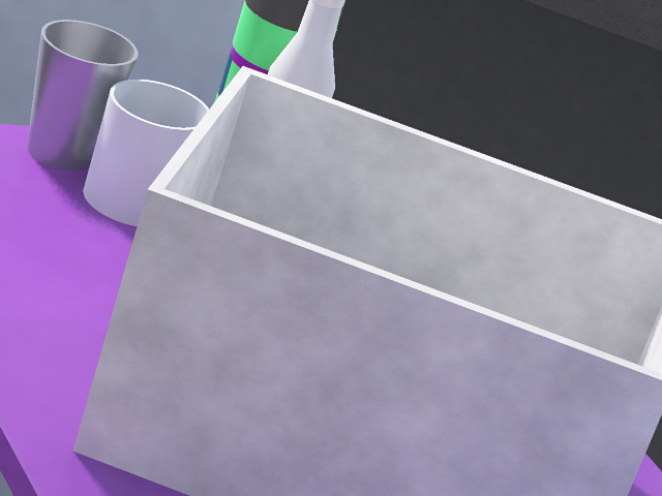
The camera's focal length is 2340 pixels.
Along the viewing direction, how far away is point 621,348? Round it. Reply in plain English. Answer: It's 1.8 m away.
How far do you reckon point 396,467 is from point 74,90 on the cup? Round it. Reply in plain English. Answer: About 0.6 m, straight-line.
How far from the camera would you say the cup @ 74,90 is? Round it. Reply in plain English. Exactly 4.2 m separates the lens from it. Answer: It's 4.2 m away.
